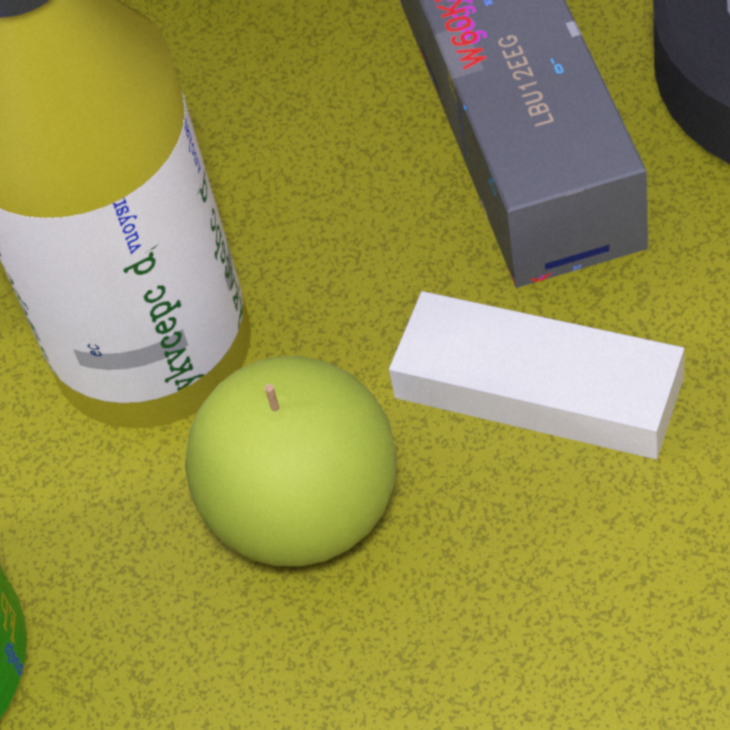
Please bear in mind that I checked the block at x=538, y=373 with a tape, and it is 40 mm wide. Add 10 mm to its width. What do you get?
50 mm.
